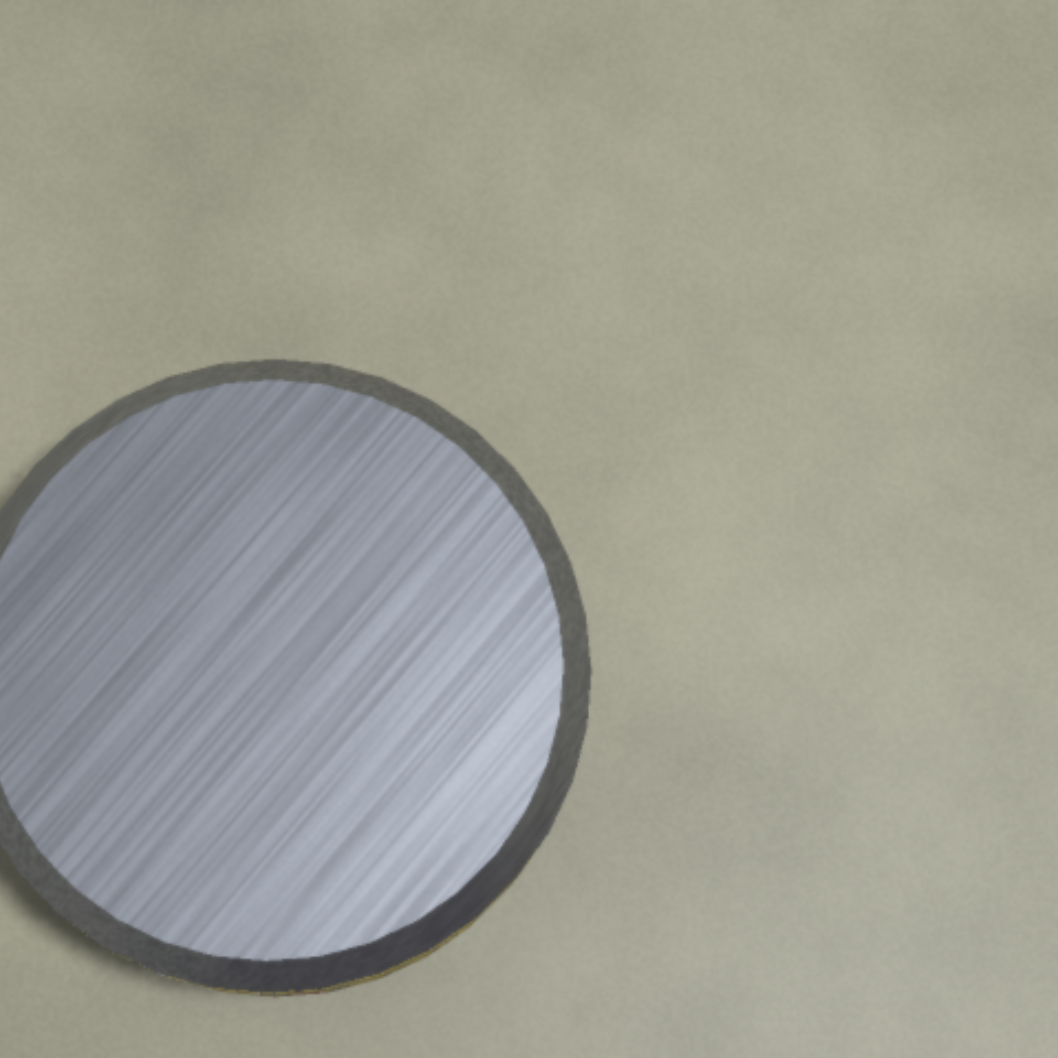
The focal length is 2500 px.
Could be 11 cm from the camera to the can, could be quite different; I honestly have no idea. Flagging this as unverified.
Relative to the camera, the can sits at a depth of 32.9 cm.
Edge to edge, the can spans 8.4 cm.
